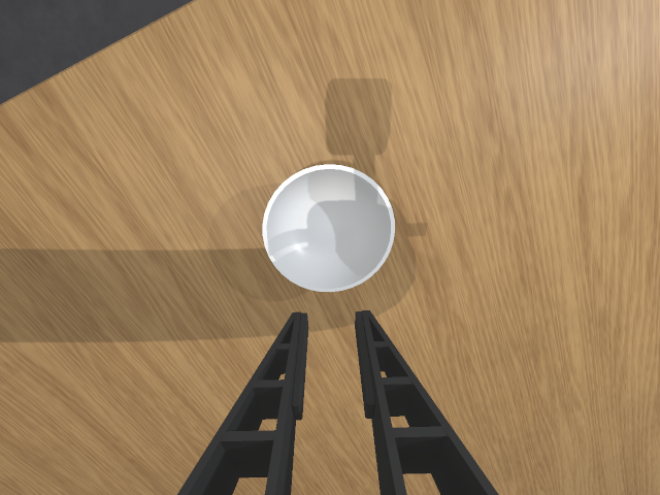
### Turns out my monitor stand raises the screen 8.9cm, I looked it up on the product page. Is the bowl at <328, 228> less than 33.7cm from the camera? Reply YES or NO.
YES

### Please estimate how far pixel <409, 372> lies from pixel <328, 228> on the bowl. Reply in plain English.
In the real scene, pixel <328, 228> on the bowl and pixel <409, 372> are separated by 16.3cm, point to point.

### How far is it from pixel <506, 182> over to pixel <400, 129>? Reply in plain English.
The direct distance between pixel <506, 182> and pixel <400, 129> works out to 10.1cm.

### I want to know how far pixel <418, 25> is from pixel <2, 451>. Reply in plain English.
A straight line from pixel <418, 25> to pixel <2, 451> would be 56.1cm long.

